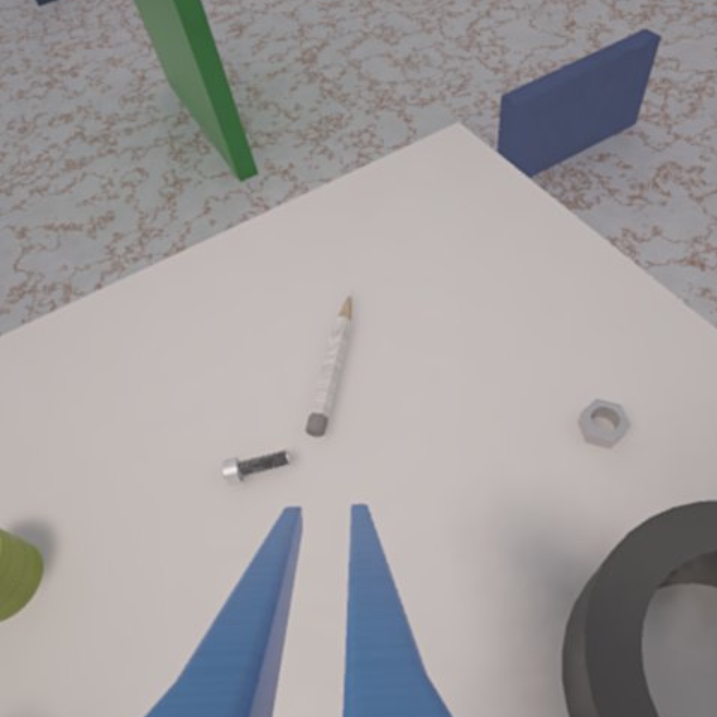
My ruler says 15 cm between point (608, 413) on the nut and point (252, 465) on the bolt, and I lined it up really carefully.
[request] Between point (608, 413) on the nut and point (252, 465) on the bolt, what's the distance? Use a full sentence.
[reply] Measured in 3D, the distance from point (608, 413) on the nut to point (252, 465) on the bolt is 15 cm.
